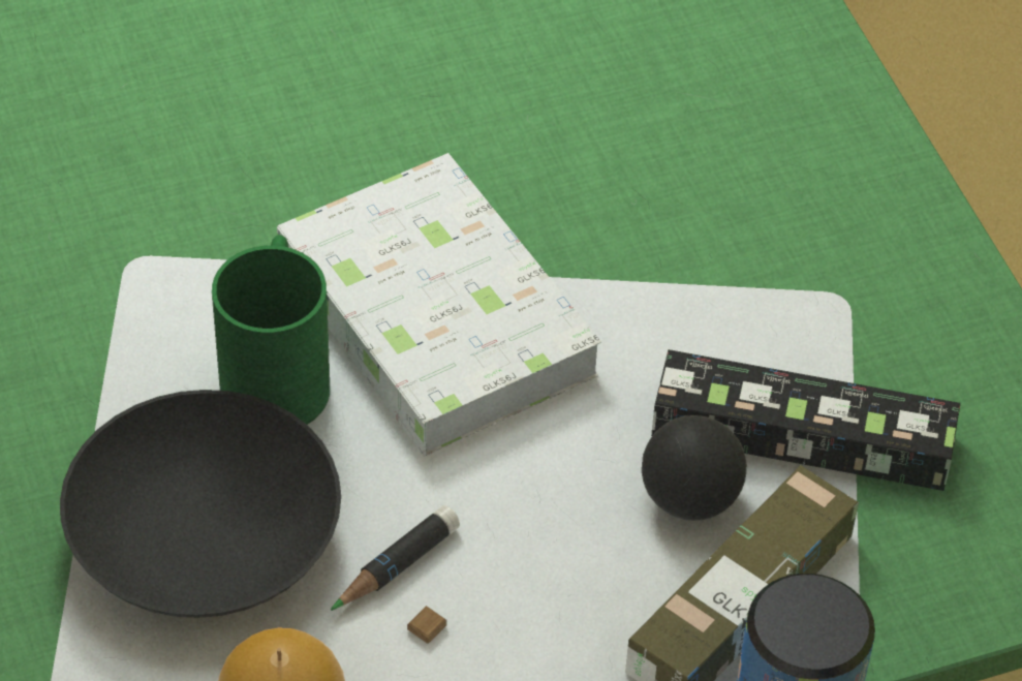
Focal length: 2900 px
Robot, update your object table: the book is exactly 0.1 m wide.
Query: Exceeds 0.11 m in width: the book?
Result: no
